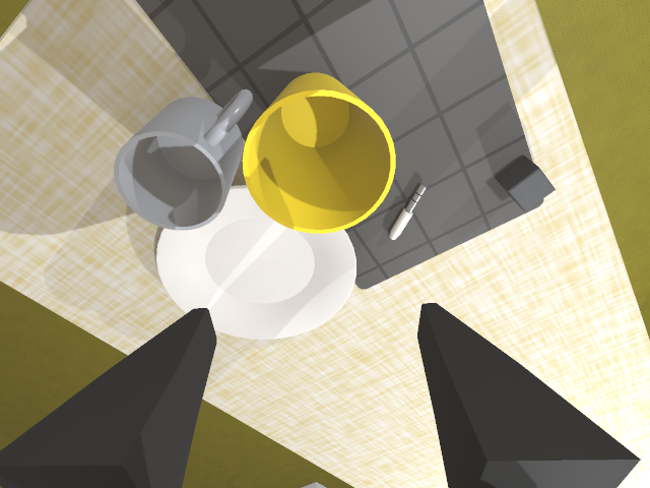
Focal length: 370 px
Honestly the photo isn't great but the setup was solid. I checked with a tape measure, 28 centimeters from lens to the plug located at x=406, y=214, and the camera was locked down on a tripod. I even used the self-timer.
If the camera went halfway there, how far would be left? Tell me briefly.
That would be 14 centimeters.
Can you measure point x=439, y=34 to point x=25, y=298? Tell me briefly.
130.2 centimeters
